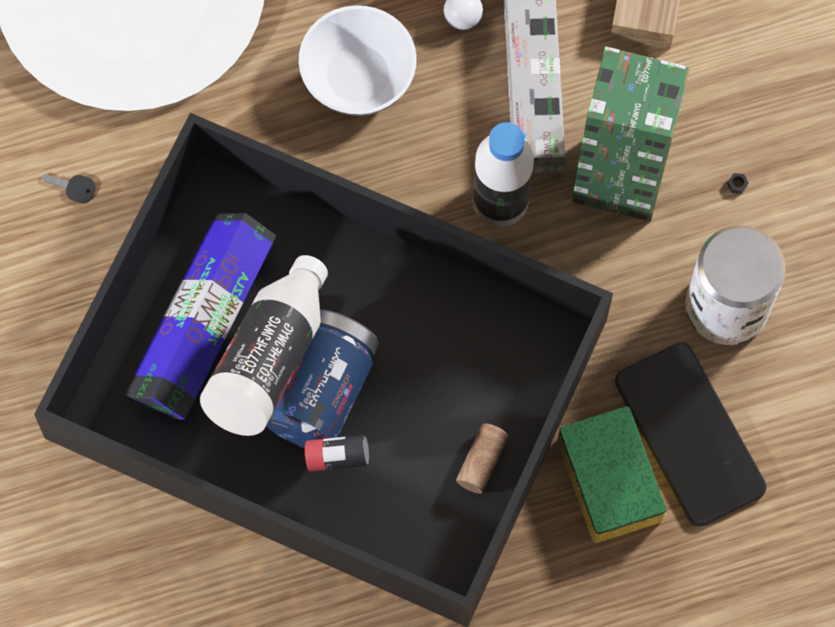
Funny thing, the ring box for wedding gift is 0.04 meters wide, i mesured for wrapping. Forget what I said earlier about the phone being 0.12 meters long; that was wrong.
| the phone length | 0.15 meters. |
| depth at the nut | 2.45 meters. |
